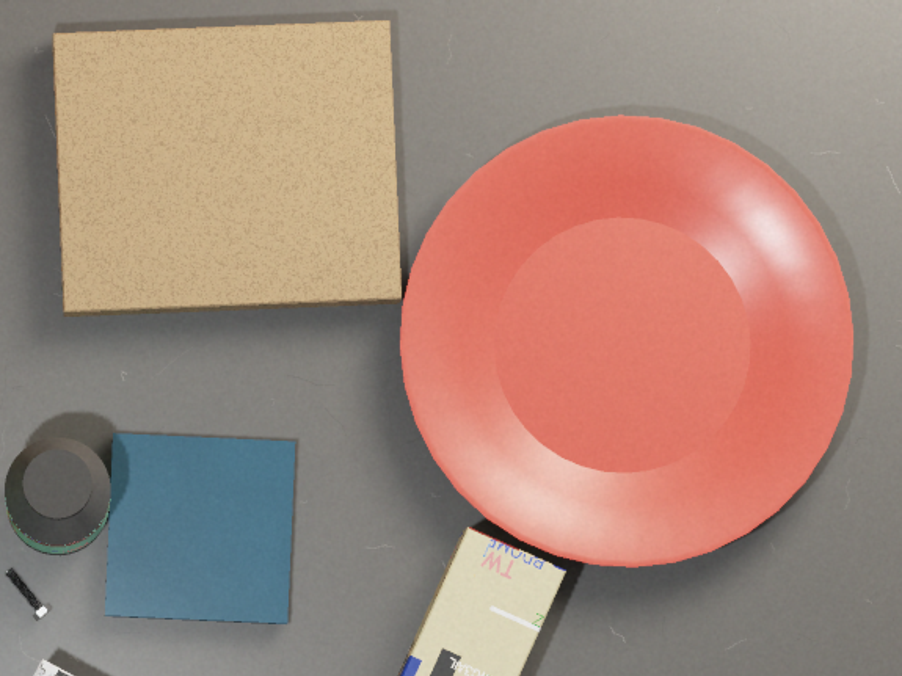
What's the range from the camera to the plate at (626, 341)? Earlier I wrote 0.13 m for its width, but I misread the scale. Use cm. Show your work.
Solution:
True span ≈ 20.4 cm
Edge pixels: (440, 216), (814, 466)
Span in pixels = sqrt((814 - 440)^2 + (466 - 216)^2) = 450 px
Focal length ≈ 5020 px
Depth = focal length * true span / span in pixels = 5020 * 20.4 / 450 = 227.6 cm
